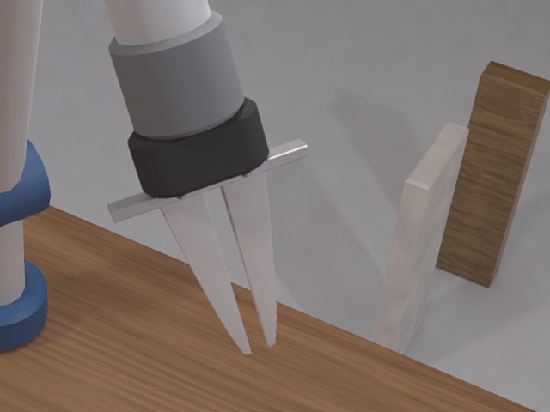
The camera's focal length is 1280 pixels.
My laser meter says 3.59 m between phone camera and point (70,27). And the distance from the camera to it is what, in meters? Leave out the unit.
3.59

